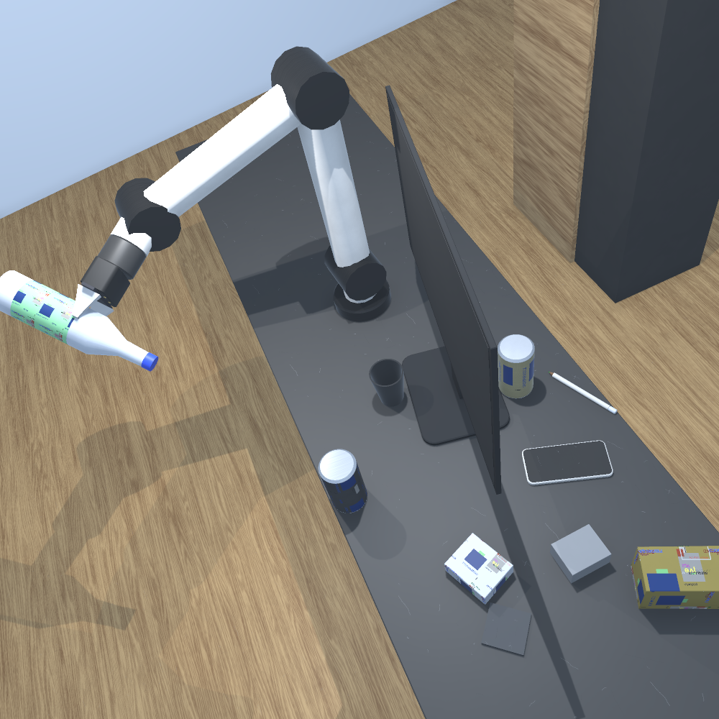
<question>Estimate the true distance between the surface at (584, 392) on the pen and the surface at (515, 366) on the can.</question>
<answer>Around 16.1 cm.</answer>
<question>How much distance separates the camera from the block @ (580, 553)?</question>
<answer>The camera is 109.5 cm from the block @ (580, 553).</answer>
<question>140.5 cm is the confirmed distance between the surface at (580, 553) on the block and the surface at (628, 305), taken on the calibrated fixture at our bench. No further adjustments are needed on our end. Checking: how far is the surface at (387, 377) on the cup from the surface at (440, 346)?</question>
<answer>14.6 cm</answer>
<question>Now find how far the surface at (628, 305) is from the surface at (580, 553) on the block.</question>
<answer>Using the given value, 140.5 cm.</answer>
